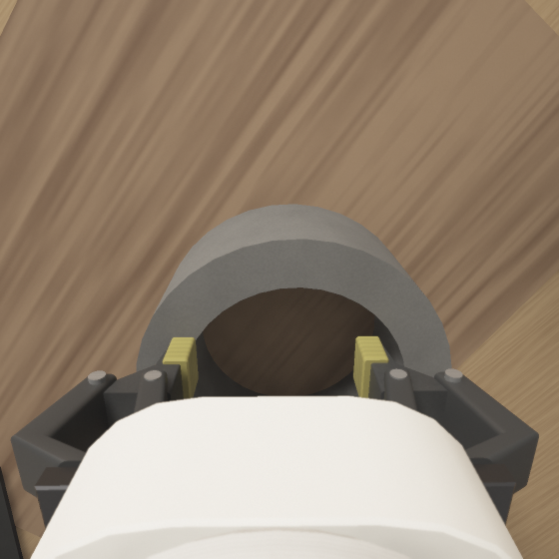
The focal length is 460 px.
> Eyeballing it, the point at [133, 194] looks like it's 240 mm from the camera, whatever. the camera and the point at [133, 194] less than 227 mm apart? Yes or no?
yes
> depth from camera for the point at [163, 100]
167 mm
